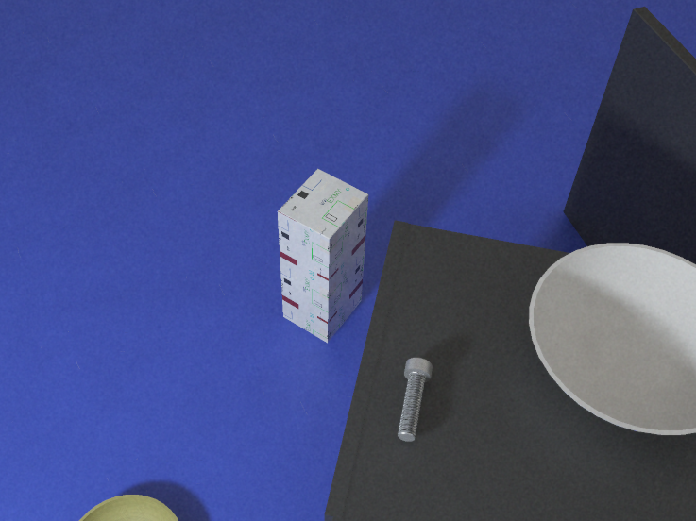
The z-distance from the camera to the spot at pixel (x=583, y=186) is 42 inches.
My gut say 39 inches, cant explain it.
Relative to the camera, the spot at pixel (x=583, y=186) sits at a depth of 42 inches.
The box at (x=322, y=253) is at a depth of 34.4 inches.
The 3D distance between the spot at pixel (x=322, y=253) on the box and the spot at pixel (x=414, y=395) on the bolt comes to 12.2 inches.
